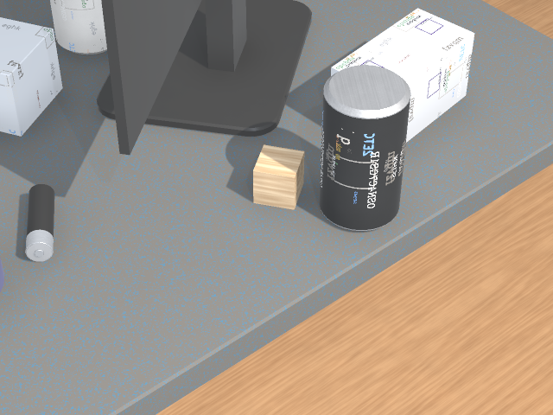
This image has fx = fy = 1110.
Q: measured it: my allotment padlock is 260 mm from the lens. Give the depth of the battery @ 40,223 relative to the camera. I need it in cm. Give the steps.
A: Physical size: about 2.0 cm
Edges: (27, 222), (53, 223)
Size in the image = sqrt((53 - 27)^2 + (223 - 222)^2) = 26 px
Distance from the camera = focal length * physical size / size in the image = 1110 * 2.0 / 26 = 85.4 cm
